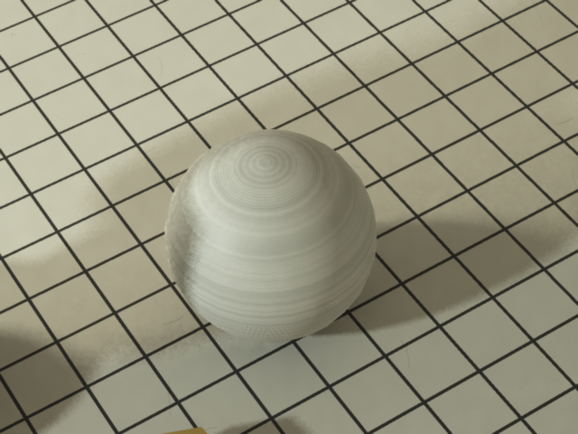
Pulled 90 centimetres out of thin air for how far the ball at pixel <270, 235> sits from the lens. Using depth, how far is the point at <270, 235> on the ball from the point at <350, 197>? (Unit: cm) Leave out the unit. 3
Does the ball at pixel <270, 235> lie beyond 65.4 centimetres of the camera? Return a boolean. false
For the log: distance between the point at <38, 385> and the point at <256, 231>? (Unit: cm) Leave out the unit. 9.5
